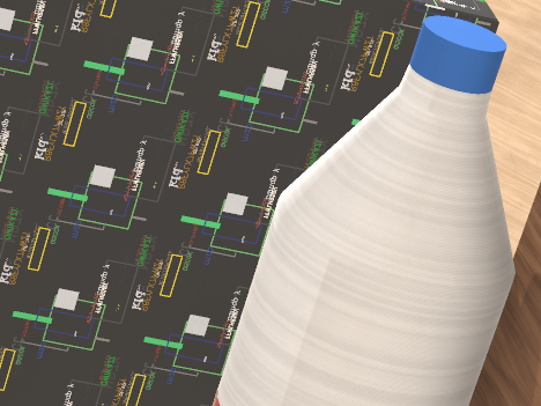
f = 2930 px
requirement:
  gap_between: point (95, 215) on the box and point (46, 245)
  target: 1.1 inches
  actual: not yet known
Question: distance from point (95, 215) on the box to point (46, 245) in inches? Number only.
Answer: 0.9

